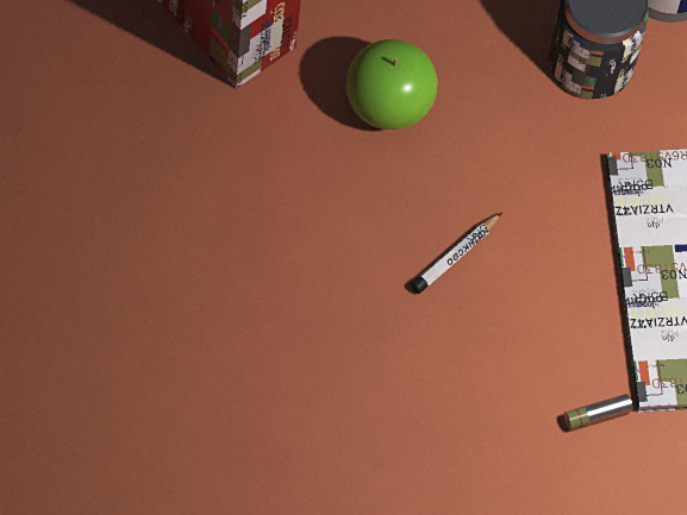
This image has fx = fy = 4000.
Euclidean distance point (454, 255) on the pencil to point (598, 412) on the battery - 0.17 m
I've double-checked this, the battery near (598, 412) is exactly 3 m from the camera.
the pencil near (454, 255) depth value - 3.05 m
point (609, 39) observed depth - 3.04 m
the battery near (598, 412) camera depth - 3 m
